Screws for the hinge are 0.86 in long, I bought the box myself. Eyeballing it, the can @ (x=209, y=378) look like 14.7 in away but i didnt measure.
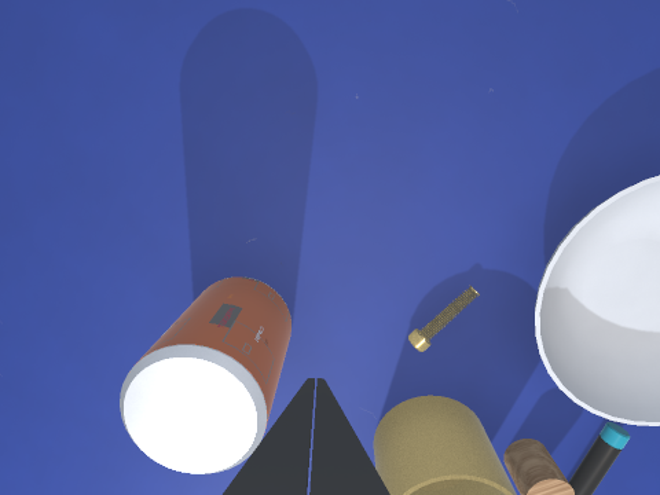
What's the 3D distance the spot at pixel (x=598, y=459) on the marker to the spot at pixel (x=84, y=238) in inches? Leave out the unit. 16.4
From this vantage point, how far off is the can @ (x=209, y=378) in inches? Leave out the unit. 7.5
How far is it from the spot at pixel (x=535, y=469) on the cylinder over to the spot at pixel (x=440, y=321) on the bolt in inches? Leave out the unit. 5.1
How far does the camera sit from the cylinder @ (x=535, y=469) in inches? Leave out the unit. 11.5
